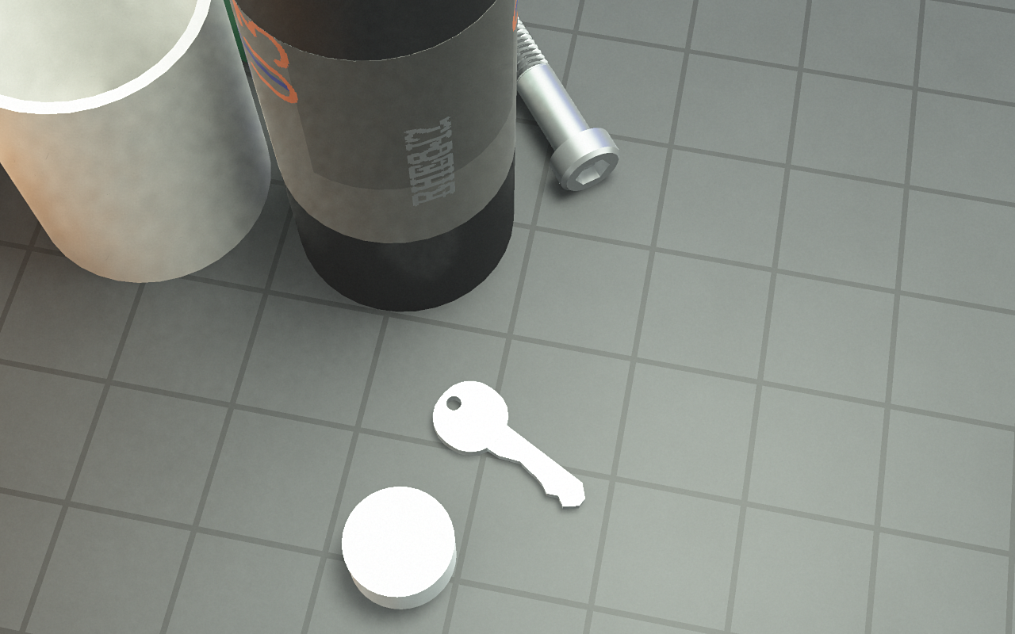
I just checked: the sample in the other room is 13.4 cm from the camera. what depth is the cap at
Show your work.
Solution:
True size ≈ 2.7 cm
Edge pixels: (344, 555), (454, 541)
Size in the image = √((454 − 344)² + (555 − 541)²) = 111 px
Focal length ≈ 1340 px
Depth = focal length × true size ÷ size in the image = 1340 × 2.7 ÷ 111 = 32.6 cm
